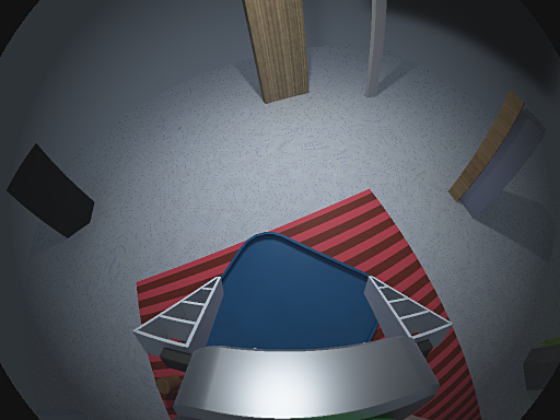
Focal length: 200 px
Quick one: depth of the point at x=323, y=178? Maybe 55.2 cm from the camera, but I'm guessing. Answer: It's roughly 137.1 cm from the lens.
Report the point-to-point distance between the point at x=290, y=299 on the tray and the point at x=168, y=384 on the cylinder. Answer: ~25.8 cm
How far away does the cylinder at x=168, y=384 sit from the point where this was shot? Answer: It's about 19.4 cm away.
